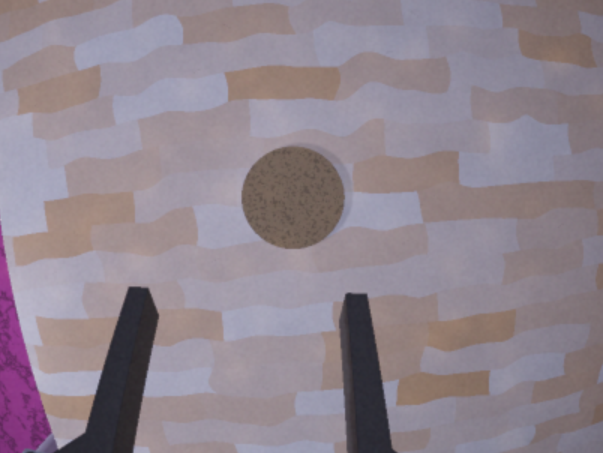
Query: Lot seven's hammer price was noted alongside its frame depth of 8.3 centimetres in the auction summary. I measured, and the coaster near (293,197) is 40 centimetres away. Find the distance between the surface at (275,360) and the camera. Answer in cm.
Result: 42.5
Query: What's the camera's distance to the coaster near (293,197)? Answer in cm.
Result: 40
